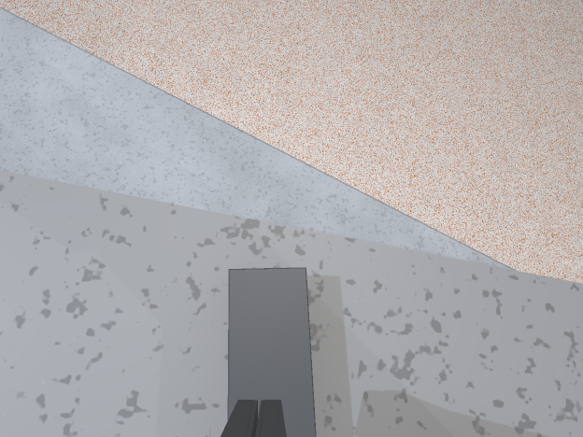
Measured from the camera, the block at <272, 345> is 15.9 centimeters away.
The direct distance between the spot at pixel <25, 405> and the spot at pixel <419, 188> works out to 116.2 centimeters.
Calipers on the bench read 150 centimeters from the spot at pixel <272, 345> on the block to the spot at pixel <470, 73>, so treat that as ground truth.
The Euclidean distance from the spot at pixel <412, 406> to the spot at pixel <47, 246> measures 18.9 centimeters.
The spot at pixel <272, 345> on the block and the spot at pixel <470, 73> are 150 centimeters apart.
